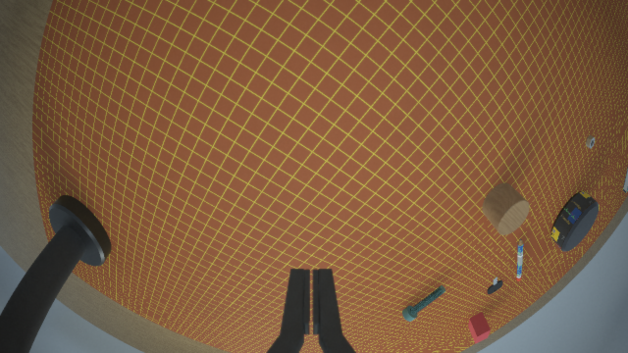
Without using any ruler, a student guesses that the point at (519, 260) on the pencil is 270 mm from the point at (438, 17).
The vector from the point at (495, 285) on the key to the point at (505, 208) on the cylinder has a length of 201 mm.
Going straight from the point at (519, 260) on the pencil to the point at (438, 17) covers 310 mm.
